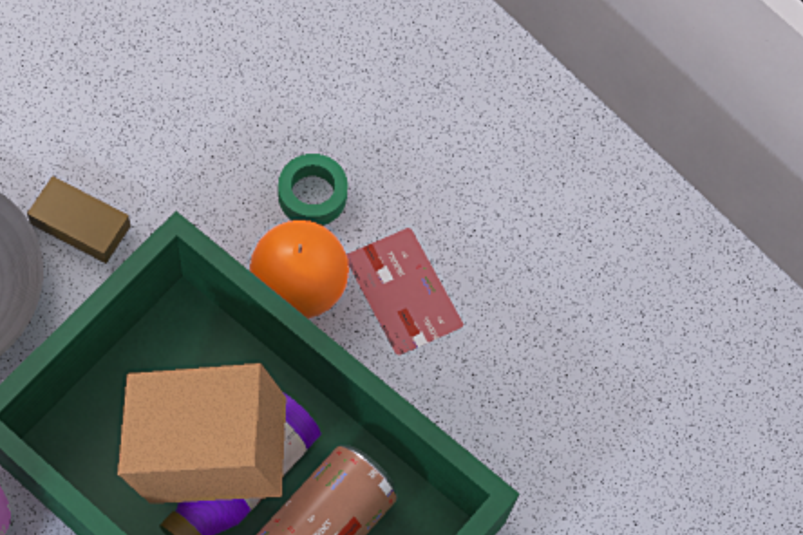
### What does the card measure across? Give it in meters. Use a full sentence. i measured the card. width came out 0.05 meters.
The width of the card is 0.05 meters.

